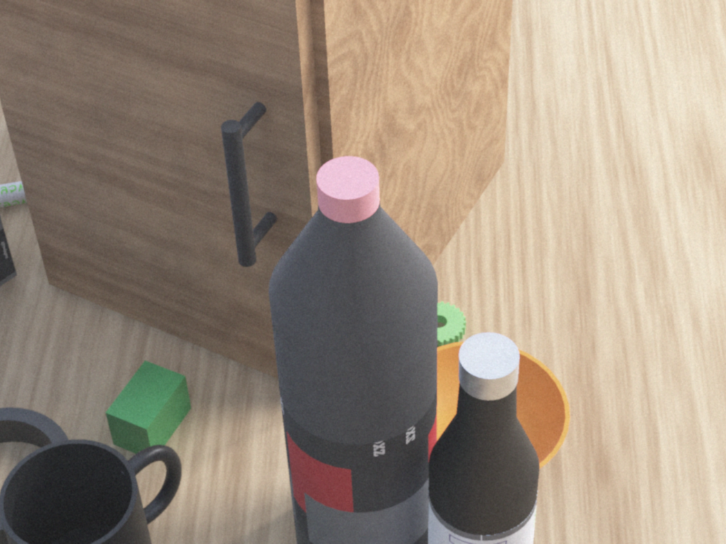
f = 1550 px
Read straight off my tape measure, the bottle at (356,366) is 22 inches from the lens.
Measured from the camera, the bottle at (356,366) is 22 inches away.
